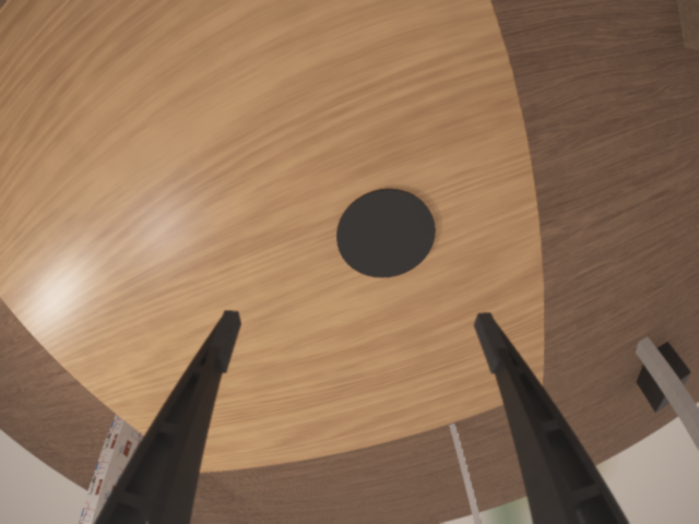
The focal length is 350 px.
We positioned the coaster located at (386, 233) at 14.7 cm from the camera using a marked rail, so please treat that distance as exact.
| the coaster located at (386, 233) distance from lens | 14.7 cm |
